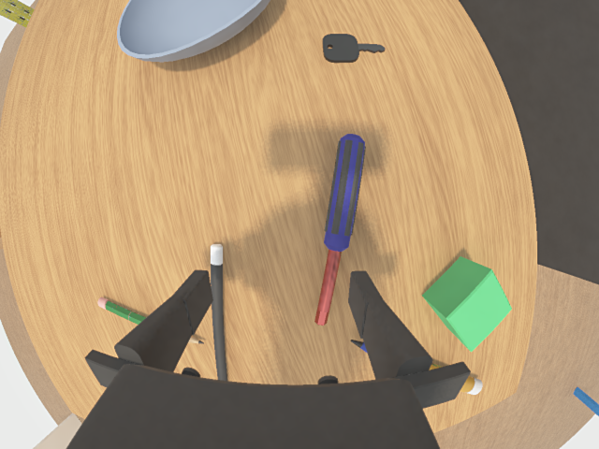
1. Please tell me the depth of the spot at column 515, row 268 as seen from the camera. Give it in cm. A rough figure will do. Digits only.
14
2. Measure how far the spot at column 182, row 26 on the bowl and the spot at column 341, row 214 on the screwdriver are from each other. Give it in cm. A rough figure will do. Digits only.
20
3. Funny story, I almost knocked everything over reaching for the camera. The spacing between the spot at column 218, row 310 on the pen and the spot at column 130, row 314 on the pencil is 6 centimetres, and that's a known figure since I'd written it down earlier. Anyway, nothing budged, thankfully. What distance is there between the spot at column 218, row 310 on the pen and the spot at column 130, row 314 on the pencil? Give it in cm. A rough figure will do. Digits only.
6
